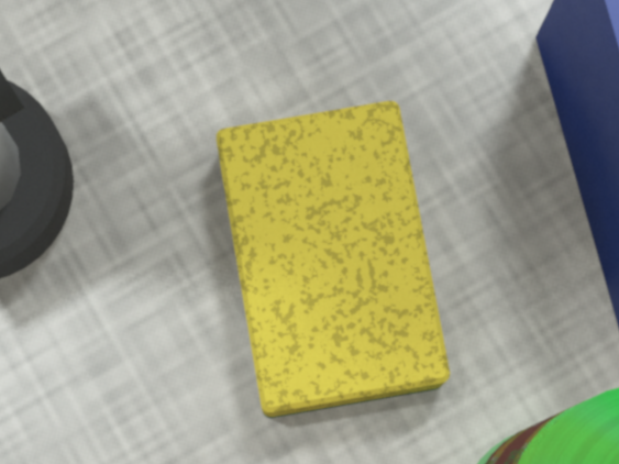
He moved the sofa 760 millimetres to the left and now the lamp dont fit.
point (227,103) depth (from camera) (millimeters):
690
